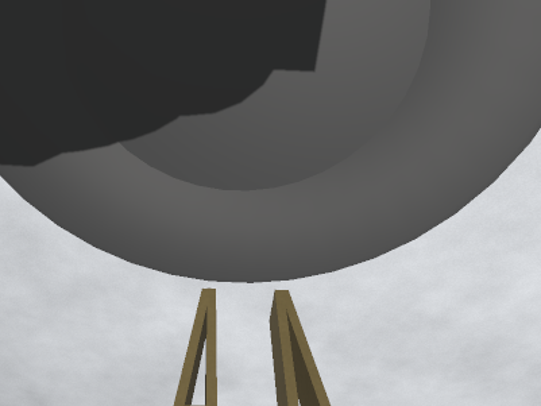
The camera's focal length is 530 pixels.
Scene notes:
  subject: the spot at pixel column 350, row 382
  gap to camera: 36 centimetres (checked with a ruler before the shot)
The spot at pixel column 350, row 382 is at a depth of 36 centimetres.
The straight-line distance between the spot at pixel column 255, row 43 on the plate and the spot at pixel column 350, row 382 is 24.4 centimetres.
